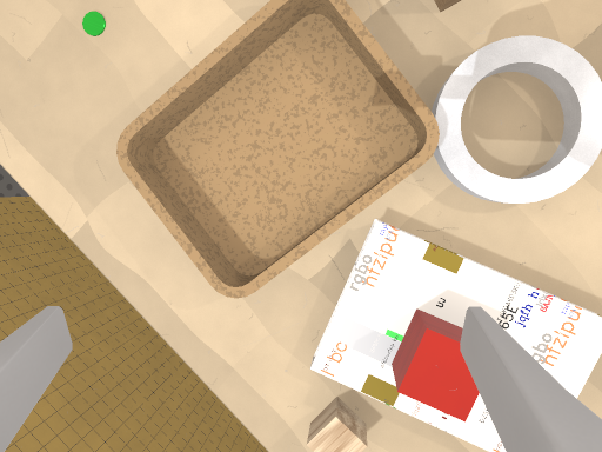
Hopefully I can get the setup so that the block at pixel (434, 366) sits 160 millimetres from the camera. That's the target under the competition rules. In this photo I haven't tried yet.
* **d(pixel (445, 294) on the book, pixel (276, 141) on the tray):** 165 millimetres
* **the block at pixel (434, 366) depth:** 270 millimetres
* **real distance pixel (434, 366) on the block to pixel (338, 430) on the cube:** 95 millimetres
